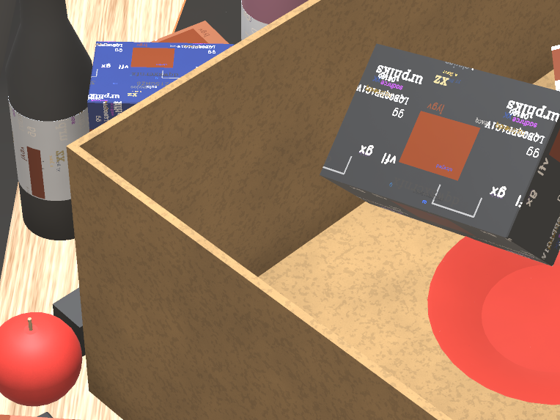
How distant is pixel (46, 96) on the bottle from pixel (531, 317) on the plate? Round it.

approx. 0.36 m

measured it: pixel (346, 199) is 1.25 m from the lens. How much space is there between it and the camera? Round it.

1.25 m

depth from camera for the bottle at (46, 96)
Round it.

approx. 1.15 m

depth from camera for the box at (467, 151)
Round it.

approx. 1.04 m

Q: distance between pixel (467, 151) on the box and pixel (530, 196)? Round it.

approx. 0.05 m

